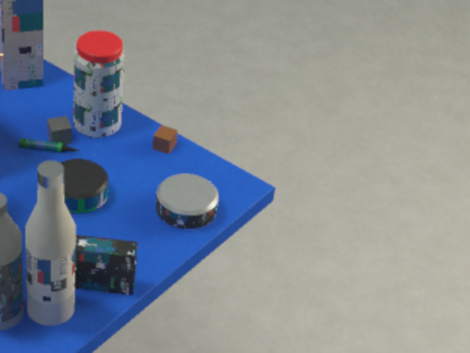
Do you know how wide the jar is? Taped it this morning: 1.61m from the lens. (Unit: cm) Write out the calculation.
Distance from the camera ≈ 161.0 cm (from the question)
Edge pixels: (73, 82), (121, 85)
Size in pixels = √((121 − 73)² + (85 − 82)²) = 48 px
Focal length ≈ 1140 px
Physical size = distance from the camera × size in pixels / focal length = 161.0 × 48 / 1140 = 6.8 cm
